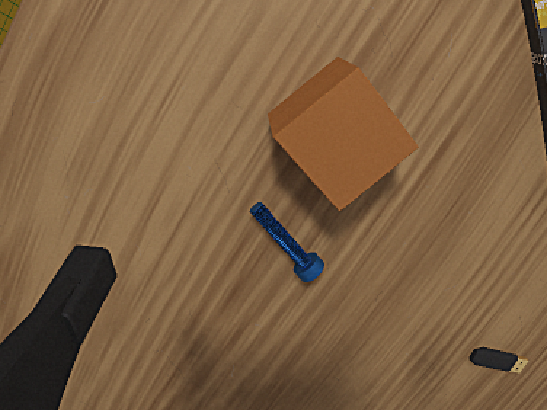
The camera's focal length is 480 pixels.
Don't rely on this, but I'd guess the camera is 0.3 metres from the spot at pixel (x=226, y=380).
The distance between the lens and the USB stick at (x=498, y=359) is 0.29 metres.
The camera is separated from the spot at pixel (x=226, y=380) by 0.29 metres.
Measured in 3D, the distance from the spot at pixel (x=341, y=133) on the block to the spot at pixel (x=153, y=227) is 0.11 metres.
